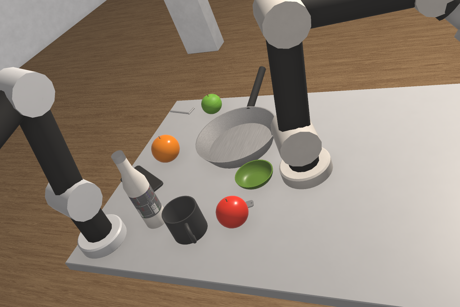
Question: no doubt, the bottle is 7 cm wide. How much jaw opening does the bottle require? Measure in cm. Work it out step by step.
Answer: True span ≈ 7.0 cm (as stated)
So the width is 7.0 cm.
